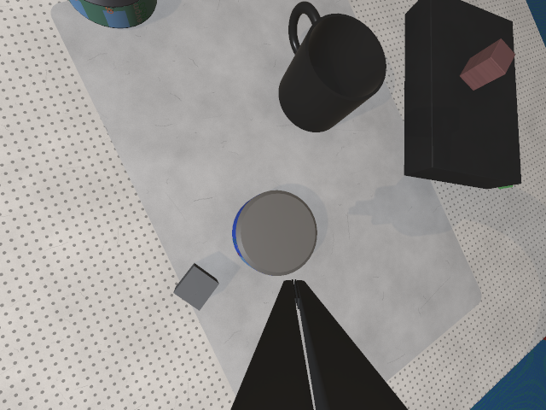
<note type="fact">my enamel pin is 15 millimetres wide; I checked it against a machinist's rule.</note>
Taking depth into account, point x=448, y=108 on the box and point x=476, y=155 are 69 millimetres apart.
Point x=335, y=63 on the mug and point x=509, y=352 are 463 millimetres apart.
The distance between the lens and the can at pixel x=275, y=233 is 259 millimetres.
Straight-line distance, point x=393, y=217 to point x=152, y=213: 287 millimetres.
